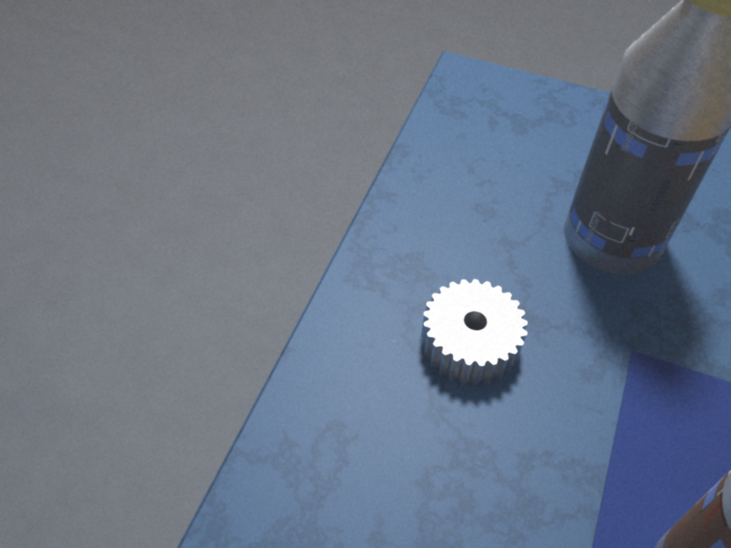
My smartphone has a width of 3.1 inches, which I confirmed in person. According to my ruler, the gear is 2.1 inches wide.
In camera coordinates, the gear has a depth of 15.3 inches.
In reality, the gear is 2.1 inches wide.
